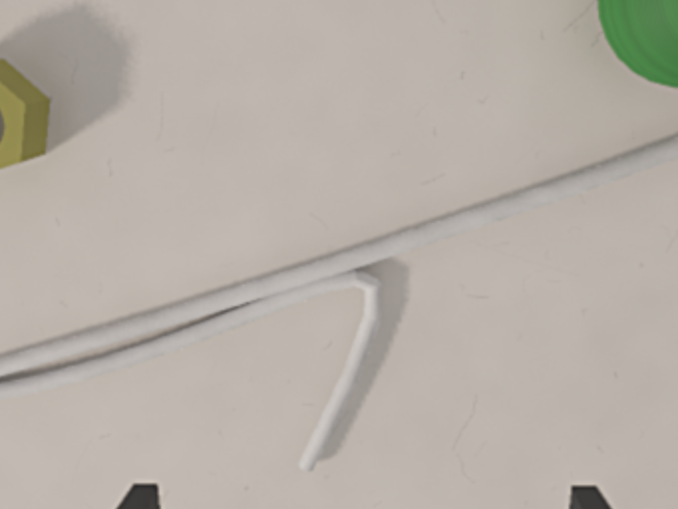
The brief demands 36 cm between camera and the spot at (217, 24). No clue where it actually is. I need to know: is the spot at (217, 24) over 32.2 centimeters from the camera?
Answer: No
